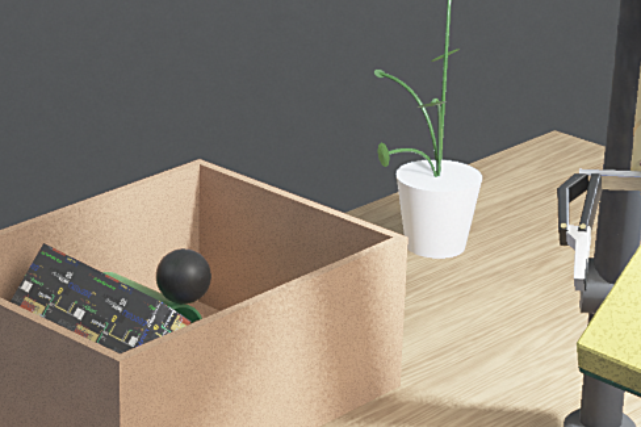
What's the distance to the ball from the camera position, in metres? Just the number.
2.14
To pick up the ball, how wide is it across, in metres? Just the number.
0.05
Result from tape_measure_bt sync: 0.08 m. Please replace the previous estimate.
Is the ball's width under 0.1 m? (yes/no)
yes
